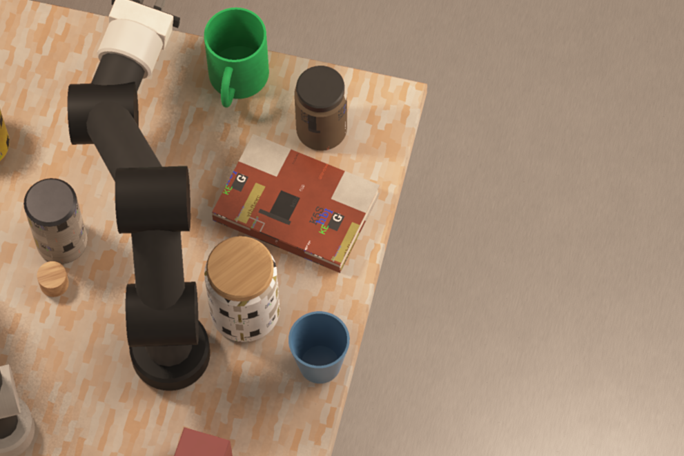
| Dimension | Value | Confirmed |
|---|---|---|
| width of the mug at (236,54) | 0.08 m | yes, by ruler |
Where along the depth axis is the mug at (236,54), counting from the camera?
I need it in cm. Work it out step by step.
Real size: about 8.0 cm, as given
Edges: (207, 60), (267, 52)
Size in pixels = sqrt((267 - 207)^2 + (60 - 52)^2) = 61 px
Focal length: about 2190 px
Depth = focal length * real size / size in pixels = 2190 * 8.0 / 61 = 287.2 cm
